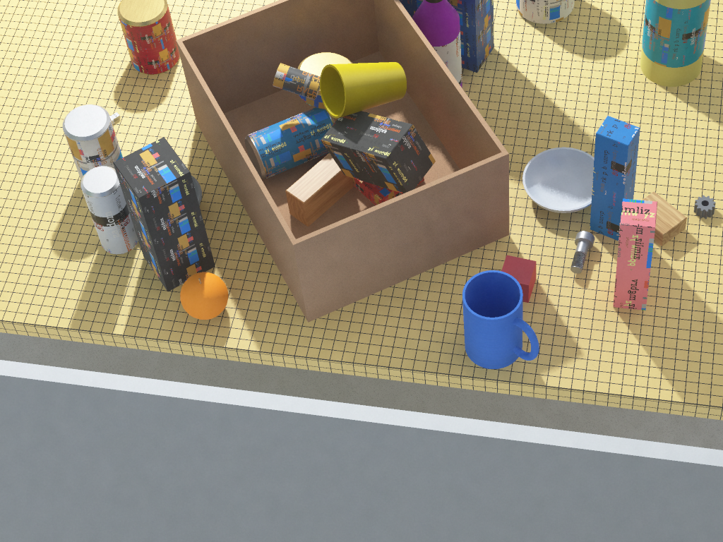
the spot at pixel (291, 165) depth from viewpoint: 7.1 feet
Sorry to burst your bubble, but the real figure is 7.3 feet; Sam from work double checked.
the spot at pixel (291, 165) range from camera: 7.3 feet
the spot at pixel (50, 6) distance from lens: 8.2 feet
